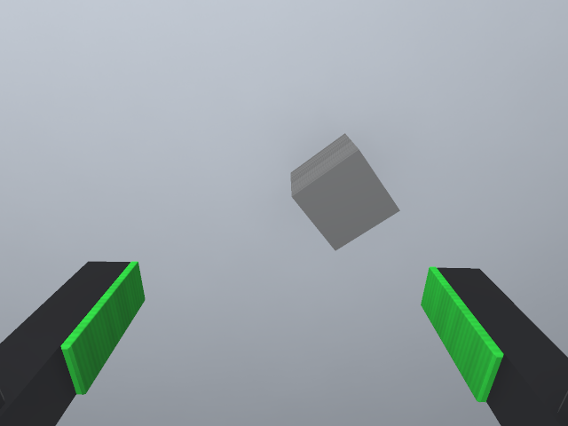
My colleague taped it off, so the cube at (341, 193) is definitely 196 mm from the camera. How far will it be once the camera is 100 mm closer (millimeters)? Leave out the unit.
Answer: 96
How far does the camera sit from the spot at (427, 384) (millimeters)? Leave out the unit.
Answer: 335
